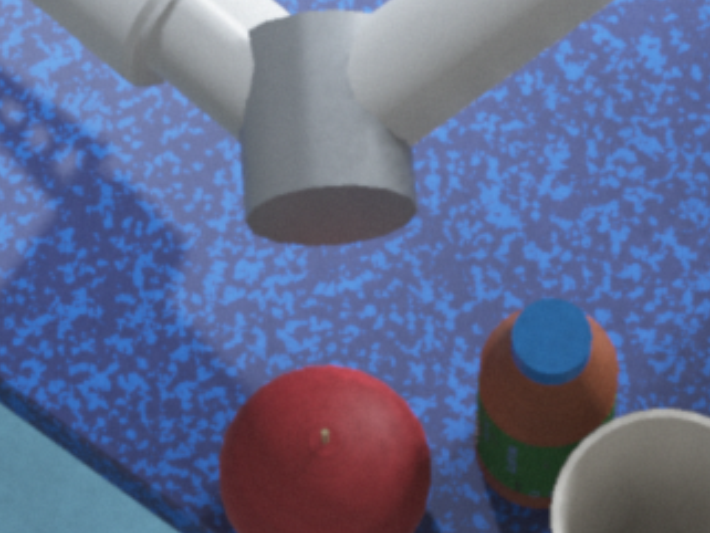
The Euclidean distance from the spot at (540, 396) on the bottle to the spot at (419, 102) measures 0.15 m.
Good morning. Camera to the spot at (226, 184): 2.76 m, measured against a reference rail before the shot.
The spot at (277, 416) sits 2.65 m from the camera.
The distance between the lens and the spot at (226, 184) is 2.76 m.
